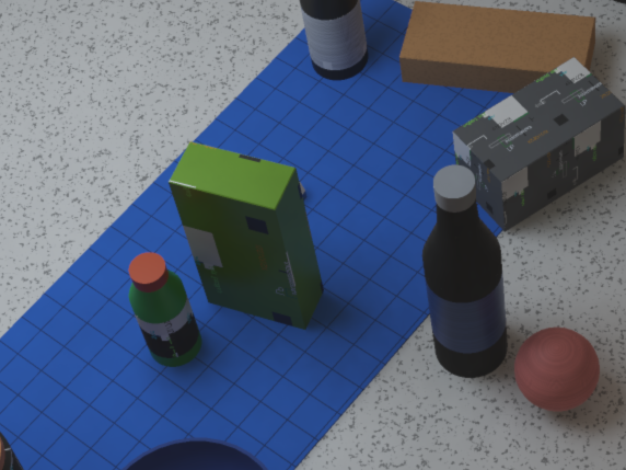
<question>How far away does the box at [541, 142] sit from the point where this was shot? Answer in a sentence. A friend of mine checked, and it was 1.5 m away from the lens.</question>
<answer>The distance between the lens and the box at [541, 142] is 1.5 m.</answer>
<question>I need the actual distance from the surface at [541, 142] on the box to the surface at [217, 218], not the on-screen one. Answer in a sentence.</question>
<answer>The segment joining the surface at [541, 142] on the box and the surface at [217, 218] has a length of 0.29 m.</answer>
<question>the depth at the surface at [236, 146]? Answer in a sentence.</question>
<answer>The camera is separated from the surface at [236, 146] by 1.64 m.</answer>
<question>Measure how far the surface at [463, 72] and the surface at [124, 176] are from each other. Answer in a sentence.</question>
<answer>Measured point to point, the surface at [463, 72] and the surface at [124, 176] are 0.33 m apart.</answer>
